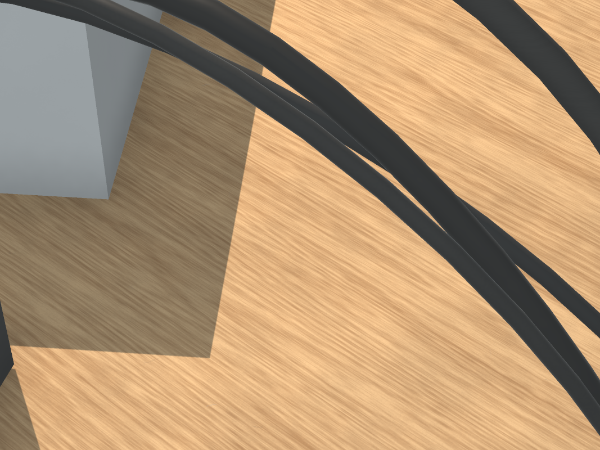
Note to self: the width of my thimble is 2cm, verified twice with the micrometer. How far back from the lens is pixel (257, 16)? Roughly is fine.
It's 85cm away.
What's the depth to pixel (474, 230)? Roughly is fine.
It's 40cm away.
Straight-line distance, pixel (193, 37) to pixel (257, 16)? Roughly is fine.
It comes to 4cm.
